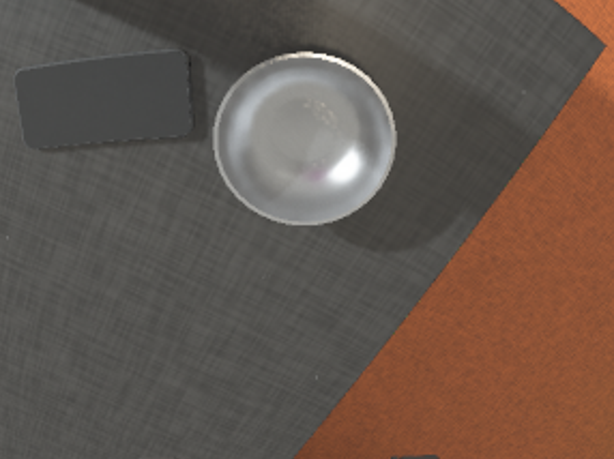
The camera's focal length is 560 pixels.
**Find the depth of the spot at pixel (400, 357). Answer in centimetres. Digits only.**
156.6

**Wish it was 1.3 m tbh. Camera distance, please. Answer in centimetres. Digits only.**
156.6

